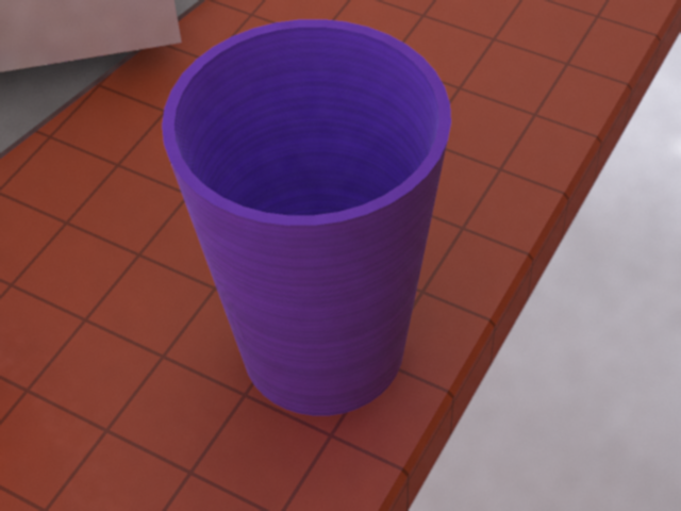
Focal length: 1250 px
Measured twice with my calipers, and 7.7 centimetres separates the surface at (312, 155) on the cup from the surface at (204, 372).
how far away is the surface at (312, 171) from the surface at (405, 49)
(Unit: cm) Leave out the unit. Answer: 5.8
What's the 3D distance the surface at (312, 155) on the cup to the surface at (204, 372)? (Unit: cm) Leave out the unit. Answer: 7.7
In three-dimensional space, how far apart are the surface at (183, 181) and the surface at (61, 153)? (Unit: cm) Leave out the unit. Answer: 16.1
